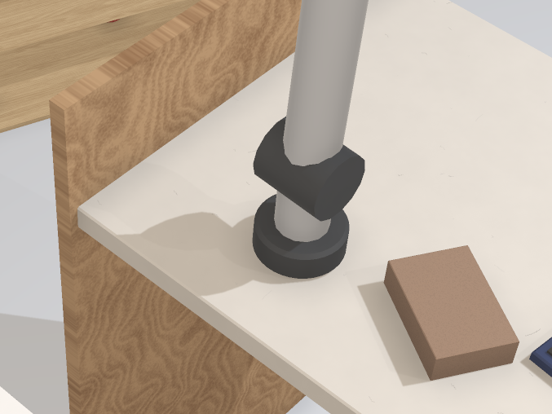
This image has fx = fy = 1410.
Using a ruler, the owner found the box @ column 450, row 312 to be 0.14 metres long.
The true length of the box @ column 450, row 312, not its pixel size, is 0.14 metres.
